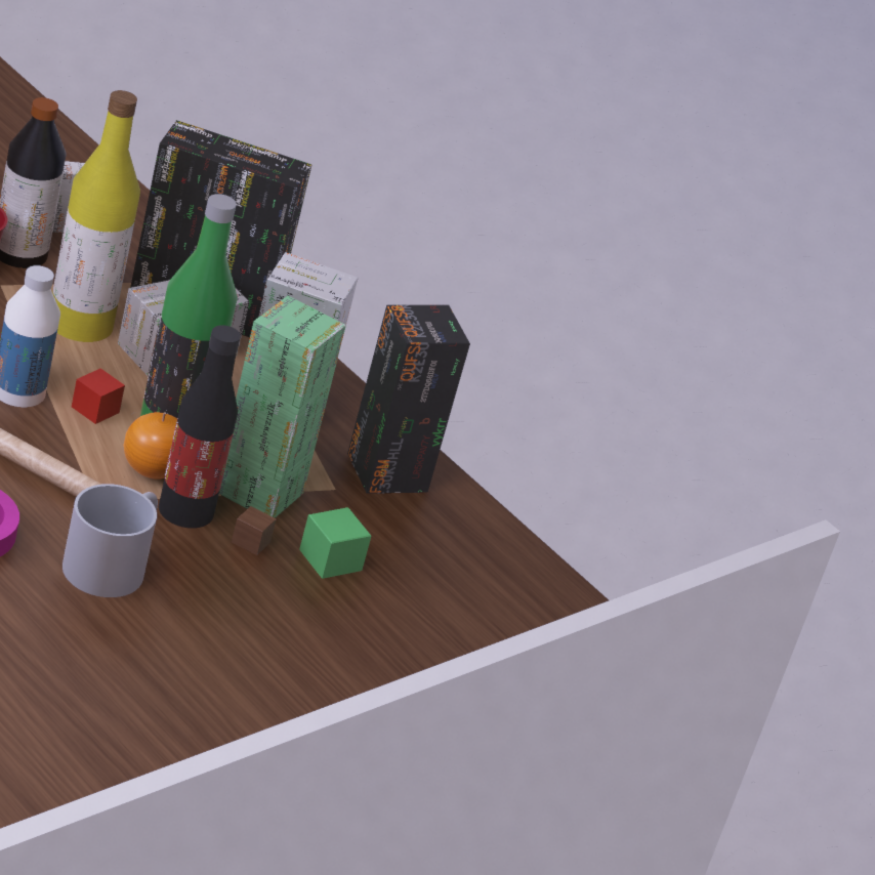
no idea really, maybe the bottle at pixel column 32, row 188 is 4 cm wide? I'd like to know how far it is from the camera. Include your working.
True span ≈ 6.5 cm
Edges: (4, 178), (60, 187)
Apparent span = √((60 − 4)² + (187 − 178)²) = 57 px
Focal length ≈ 2900 px
Depth = focal length × true span ÷ apparent span = 2900 × 6.5 ÷ 57 = 330.7 cm
